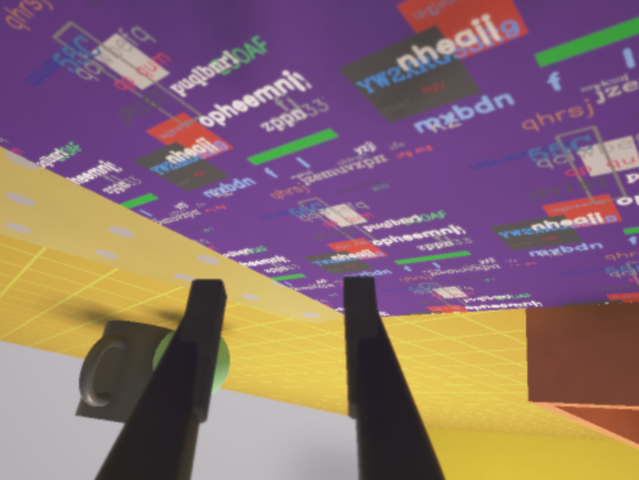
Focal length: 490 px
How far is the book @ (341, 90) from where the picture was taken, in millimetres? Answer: around 98 millimeters
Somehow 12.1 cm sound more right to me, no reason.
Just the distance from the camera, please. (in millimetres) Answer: around 98 millimeters
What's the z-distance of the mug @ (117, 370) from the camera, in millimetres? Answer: around 404 millimeters
